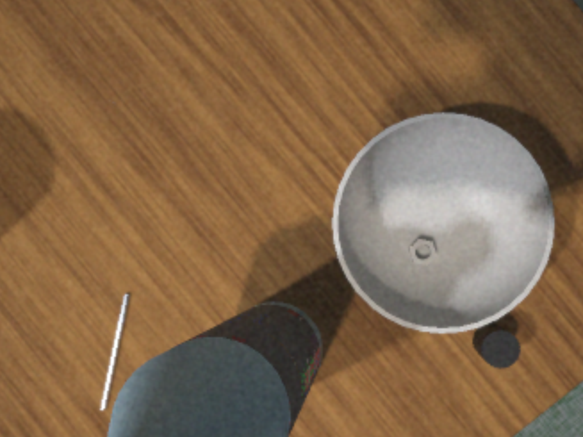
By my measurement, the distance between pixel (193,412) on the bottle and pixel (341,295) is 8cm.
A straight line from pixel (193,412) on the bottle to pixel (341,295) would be 8cm long.
